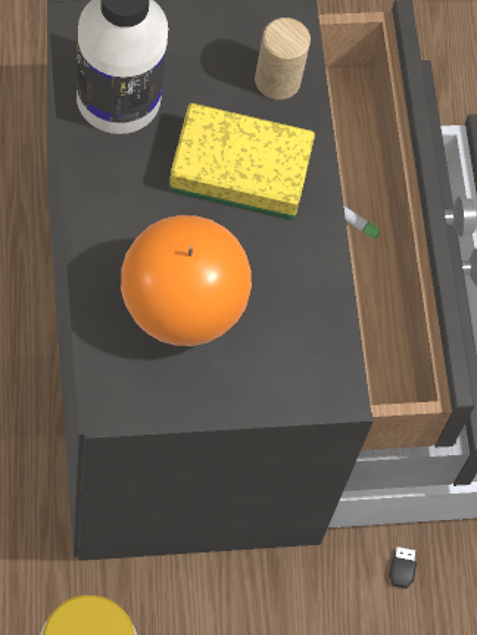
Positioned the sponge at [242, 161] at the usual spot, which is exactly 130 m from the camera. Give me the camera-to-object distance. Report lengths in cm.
I think there's been a mix-up: it looks like 130 centimeters, not 130 m.
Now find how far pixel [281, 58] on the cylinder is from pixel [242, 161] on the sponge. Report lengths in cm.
7 centimeters
